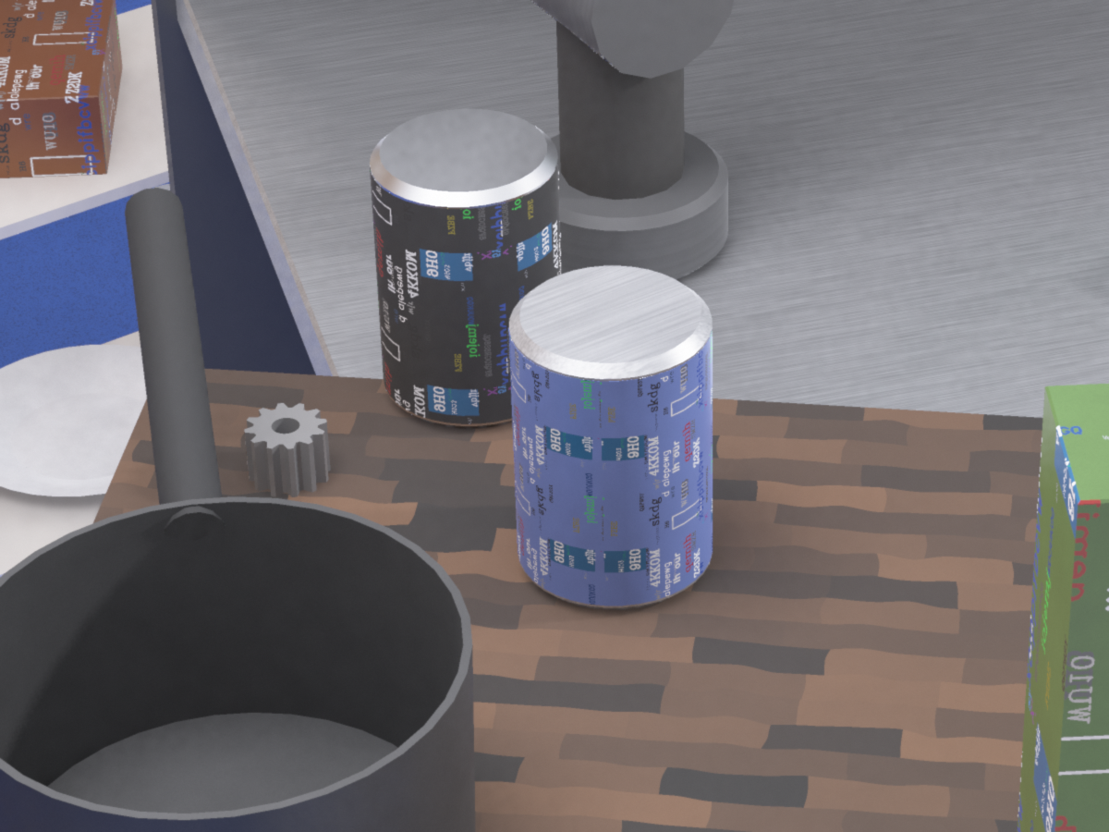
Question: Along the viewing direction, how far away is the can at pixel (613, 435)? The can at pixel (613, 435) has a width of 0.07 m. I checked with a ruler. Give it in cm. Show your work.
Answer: Physical size = 7.0 cm (from the question)
Edge pixels: (513, 438), (712, 438)
Apparent size = 712 - 513 = 199 px
Focal length: about 3500 px
Depth = focal length * physical size / apparent size = 3500 * 7.0 / 199 = 123.1 cm
